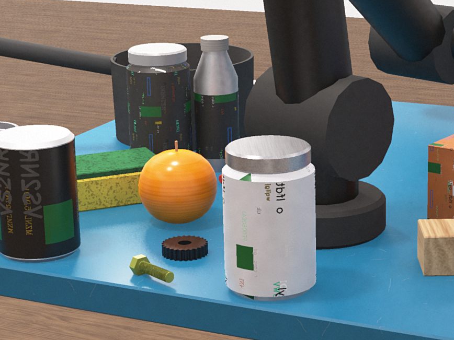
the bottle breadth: 47 millimeters.
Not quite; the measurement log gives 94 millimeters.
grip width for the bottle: 94 millimeters.
